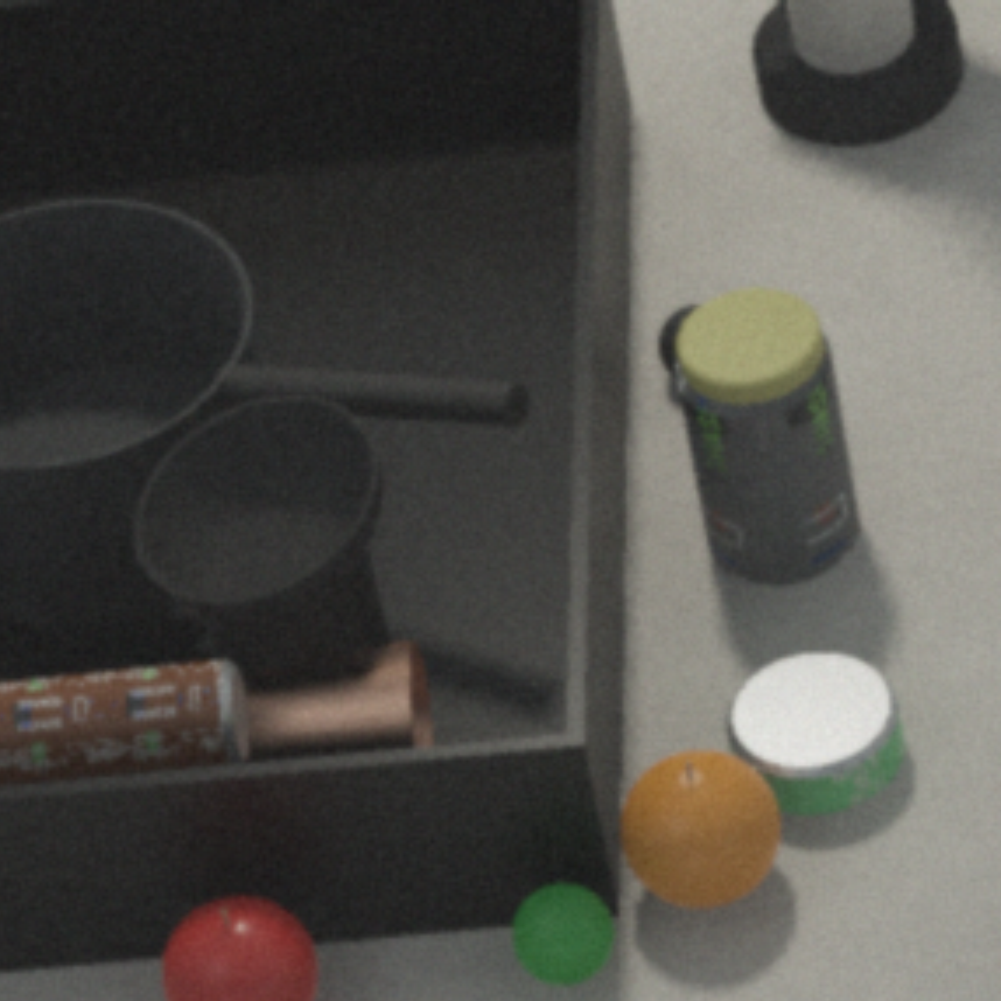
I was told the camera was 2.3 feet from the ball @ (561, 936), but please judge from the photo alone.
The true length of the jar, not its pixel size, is 0.5 feet.
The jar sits 13.2 feet from the camera.
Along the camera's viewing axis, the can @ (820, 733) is 13 feet out.
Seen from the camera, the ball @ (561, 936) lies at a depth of 12.8 feet.
